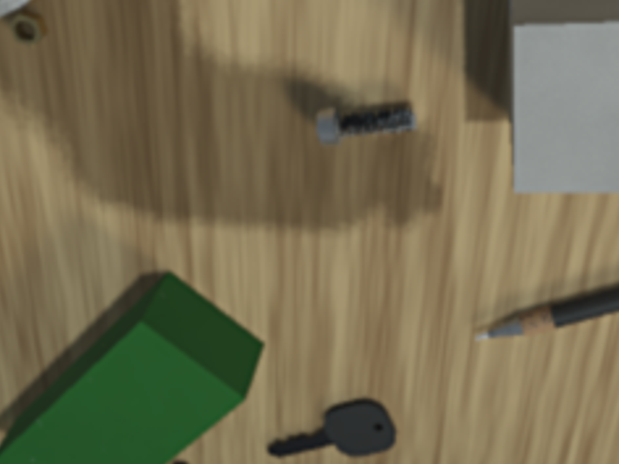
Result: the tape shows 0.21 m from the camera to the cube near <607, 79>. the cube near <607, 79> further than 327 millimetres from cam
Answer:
No.
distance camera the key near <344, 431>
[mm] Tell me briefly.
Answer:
355 millimetres from the camera.
